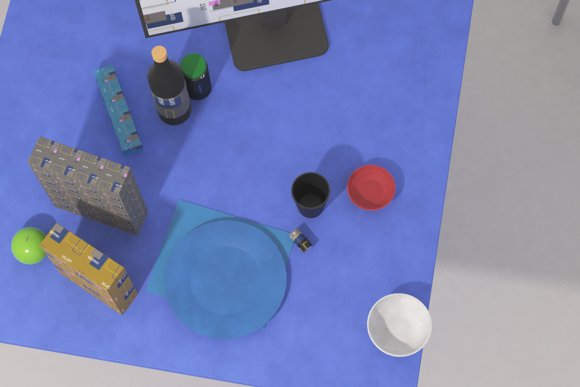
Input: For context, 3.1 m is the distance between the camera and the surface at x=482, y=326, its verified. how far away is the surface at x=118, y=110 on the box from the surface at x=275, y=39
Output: About 0.34 m
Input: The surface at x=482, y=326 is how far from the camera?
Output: 3.1 m
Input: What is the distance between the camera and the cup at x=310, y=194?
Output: About 2.43 m
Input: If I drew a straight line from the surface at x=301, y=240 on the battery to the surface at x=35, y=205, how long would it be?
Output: About 0.51 m
